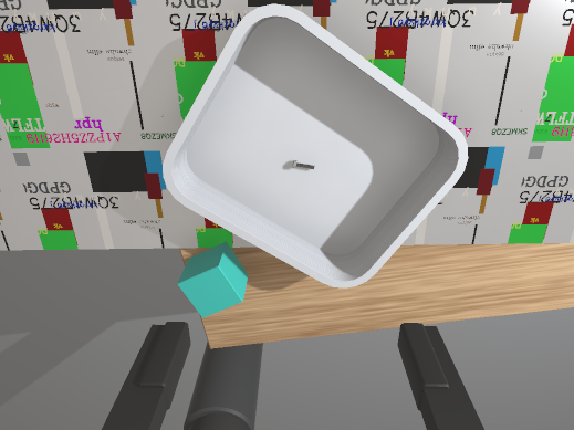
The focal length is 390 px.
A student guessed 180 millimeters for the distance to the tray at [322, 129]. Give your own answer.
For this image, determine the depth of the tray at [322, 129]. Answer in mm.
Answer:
348 millimeters.
